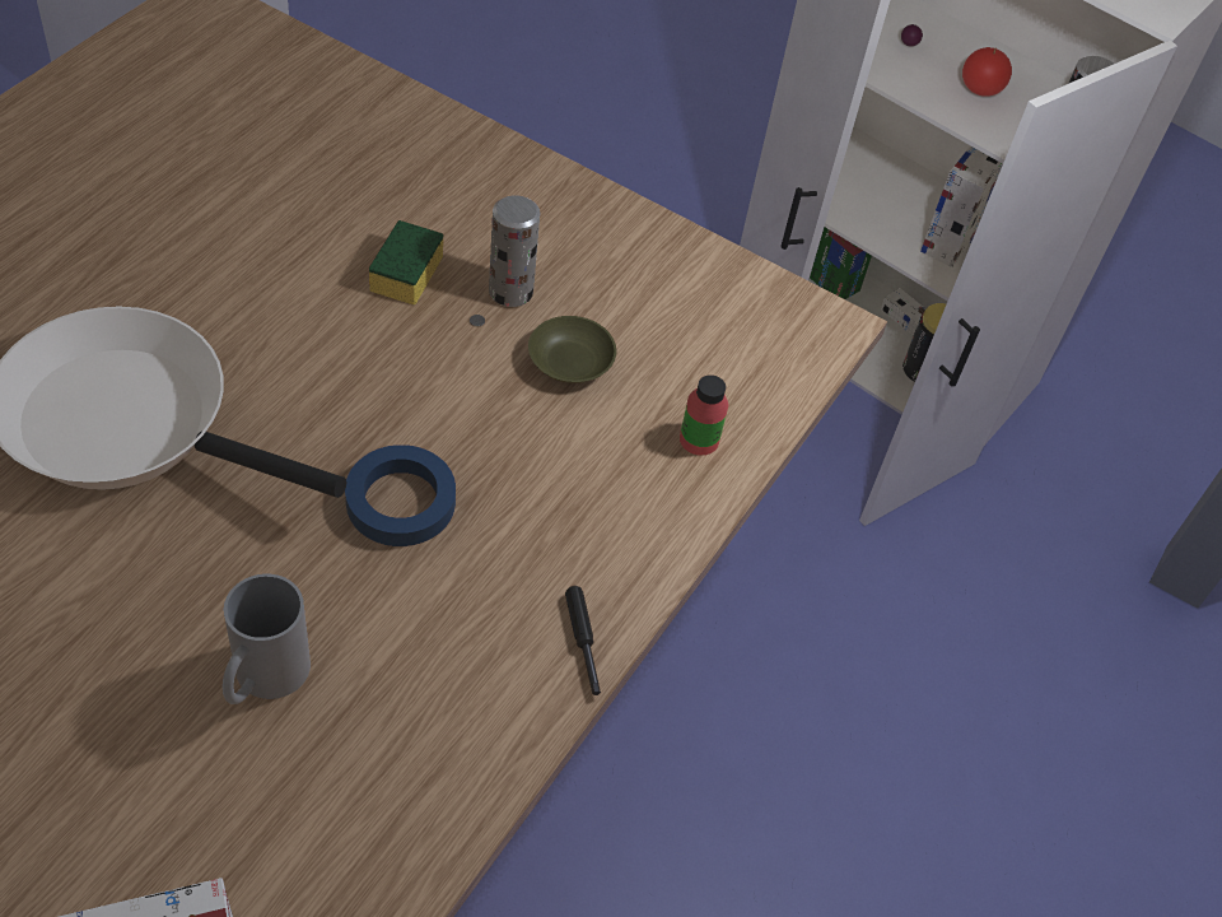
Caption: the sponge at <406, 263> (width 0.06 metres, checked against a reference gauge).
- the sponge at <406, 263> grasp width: 0.06 metres
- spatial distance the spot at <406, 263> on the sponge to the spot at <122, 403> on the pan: 0.32 metres
